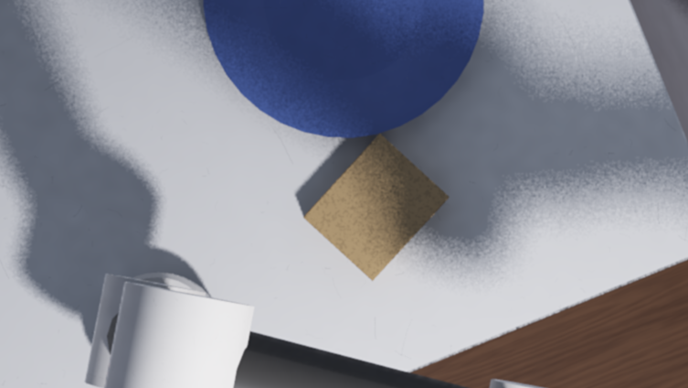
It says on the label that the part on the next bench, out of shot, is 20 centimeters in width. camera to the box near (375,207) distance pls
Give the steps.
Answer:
Physical size ~ 9.0 cm
Edges: (338, 248), (414, 165)
Size in the image = sqrt((414 - 338)**2 + (248 - 165)**2) = 113 px
Focal length ~ 1830 px
Depth = focal length * physical size / size in the image = 1830 * 9.0 / 113 = 145.8 cm
